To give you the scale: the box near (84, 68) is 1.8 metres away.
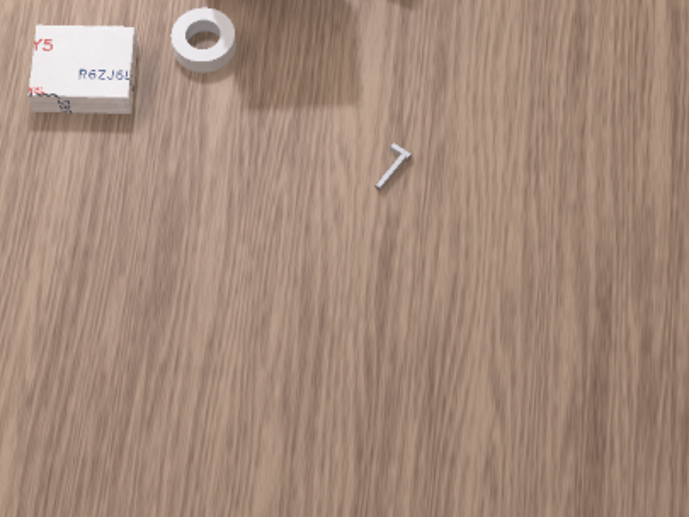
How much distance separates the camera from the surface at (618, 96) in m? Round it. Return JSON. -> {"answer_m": 1.8}
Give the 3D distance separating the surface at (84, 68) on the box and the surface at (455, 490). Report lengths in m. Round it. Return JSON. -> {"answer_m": 0.4}
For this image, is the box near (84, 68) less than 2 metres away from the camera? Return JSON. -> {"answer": true}
